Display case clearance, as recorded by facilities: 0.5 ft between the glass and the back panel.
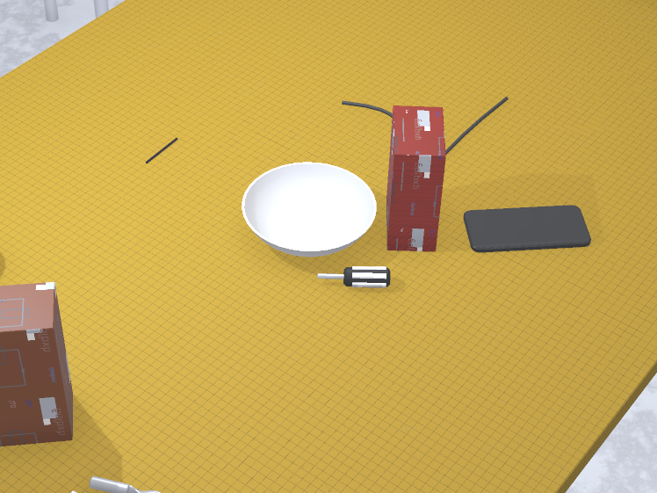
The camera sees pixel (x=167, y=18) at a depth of 6.7 ft.
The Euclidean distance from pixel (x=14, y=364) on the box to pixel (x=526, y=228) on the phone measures 2.2 ft.
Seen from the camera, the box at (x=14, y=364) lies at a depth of 4.4 ft.
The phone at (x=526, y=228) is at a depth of 5.6 ft.
